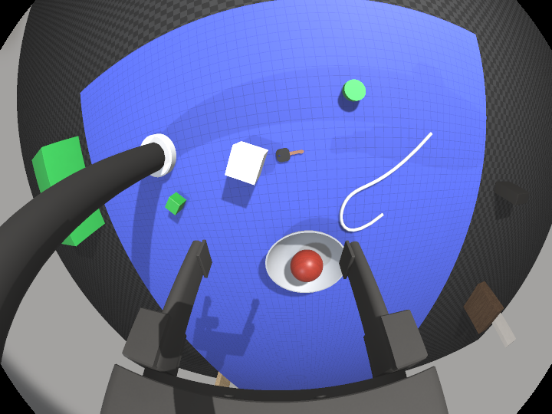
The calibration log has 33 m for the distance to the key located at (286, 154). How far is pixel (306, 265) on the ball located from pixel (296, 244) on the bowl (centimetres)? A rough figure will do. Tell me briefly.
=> 6 cm or so.
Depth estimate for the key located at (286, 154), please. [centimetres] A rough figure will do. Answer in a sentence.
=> It looks closer to 33 cm, so I'd double-check that 33 m.
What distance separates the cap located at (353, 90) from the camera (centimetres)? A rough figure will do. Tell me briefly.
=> Maybe 26 cm.
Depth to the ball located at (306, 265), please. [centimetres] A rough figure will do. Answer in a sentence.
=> The ball located at (306, 265) sits about 36 cm away.
